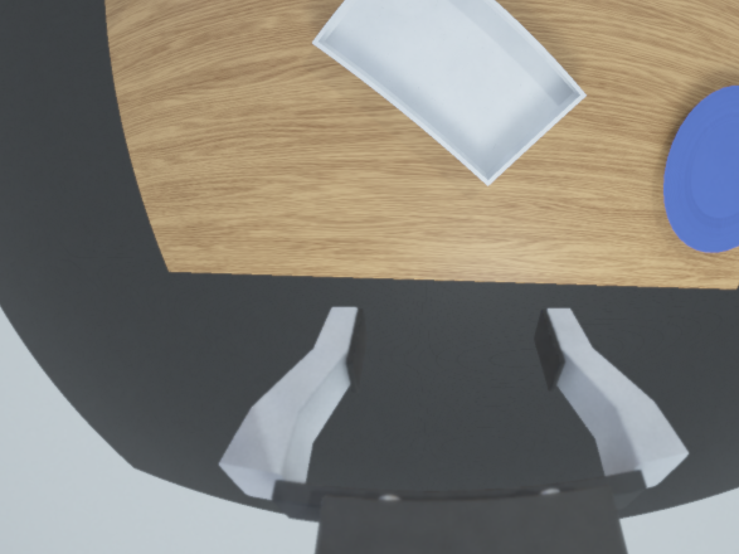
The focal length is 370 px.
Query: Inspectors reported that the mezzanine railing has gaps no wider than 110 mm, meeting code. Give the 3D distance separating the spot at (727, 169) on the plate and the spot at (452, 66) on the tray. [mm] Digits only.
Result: 396
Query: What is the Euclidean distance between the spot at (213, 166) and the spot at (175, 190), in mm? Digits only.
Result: 86
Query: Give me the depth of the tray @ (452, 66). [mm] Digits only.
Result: 340
